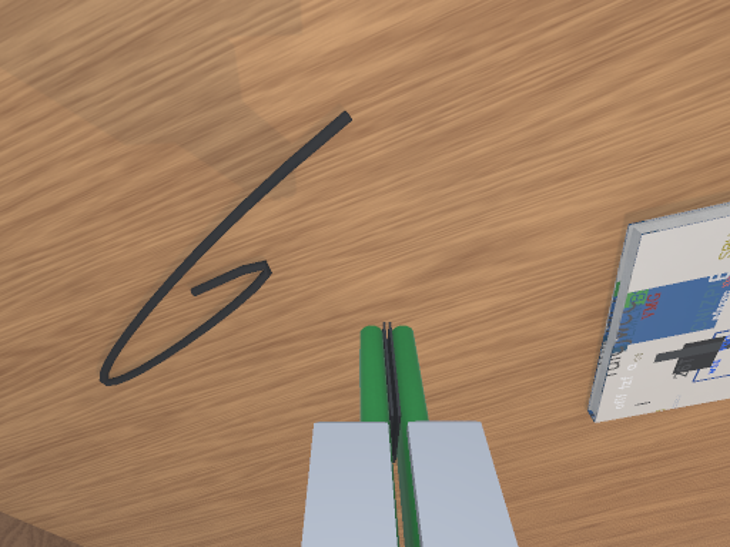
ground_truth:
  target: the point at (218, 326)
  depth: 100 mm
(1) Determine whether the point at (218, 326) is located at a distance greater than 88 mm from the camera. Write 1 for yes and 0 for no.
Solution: 1
